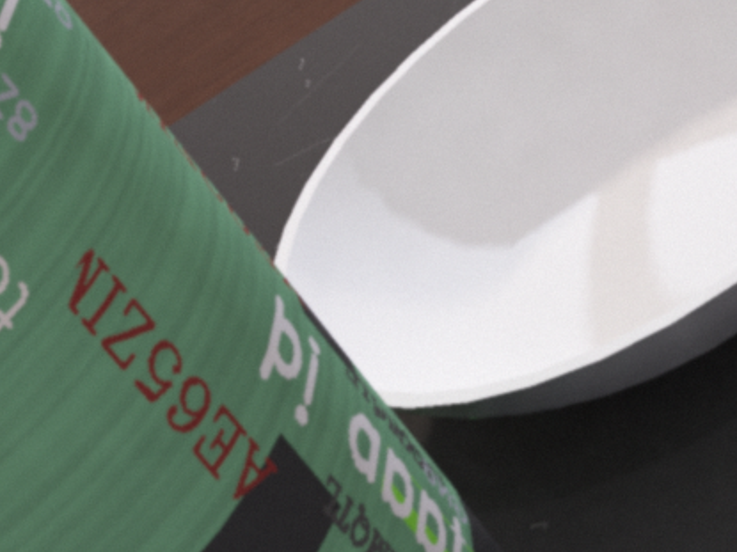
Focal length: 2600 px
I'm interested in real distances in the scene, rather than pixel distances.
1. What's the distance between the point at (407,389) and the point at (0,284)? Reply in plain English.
They're about 6 inches apart.
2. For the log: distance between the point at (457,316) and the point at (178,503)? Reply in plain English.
6.4 inches or so.
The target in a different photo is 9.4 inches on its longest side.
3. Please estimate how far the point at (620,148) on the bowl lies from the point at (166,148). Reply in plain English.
It comes to 6.8 inches.
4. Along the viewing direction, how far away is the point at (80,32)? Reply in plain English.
Around 12.2 inches.
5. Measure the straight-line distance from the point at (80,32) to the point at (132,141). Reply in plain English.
It's about 0.6 inches.
